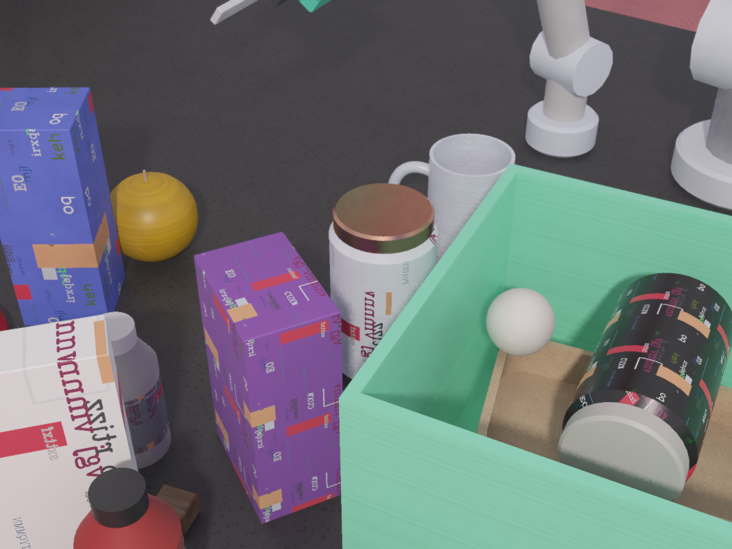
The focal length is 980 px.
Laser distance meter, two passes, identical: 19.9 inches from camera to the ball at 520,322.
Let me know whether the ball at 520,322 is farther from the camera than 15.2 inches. yes
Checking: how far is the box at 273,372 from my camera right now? 19.2 inches
